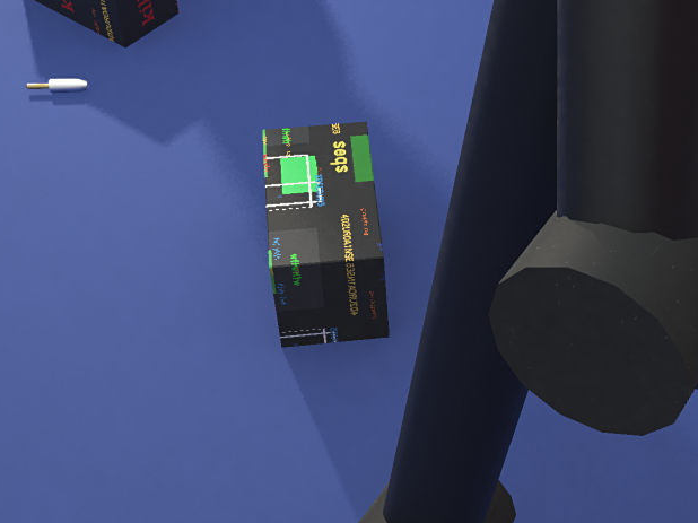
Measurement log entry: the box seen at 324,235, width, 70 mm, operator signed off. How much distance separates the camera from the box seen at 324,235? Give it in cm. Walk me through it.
Real size: about 7.0 cm (given)
Edge pixels: (268, 239), (380, 229)
Apparent size = sqrt((380 - 268)^2 + (239 - 229)^2) = 112 px
Focal length: about 1410 px
Distance = focal length * real size / apparent size = 1410 * 7.0 / 112 = 88.1 cm
